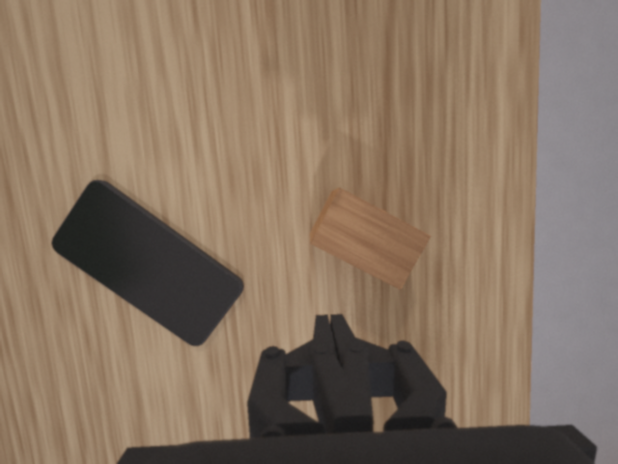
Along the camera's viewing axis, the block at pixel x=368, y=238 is 0.17 m out.
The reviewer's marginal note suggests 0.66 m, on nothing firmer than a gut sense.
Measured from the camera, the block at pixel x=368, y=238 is 0.17 m away.
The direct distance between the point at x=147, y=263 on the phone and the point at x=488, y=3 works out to 0.35 m.
